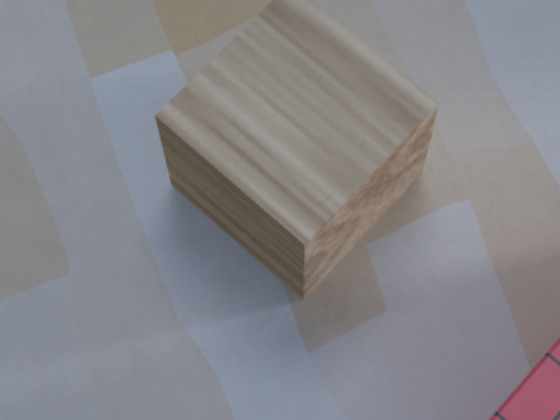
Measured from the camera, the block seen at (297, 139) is 30 cm away.
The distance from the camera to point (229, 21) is 35 cm.
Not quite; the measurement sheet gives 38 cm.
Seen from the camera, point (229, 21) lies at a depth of 38 cm.
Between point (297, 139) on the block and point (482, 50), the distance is 8 cm.
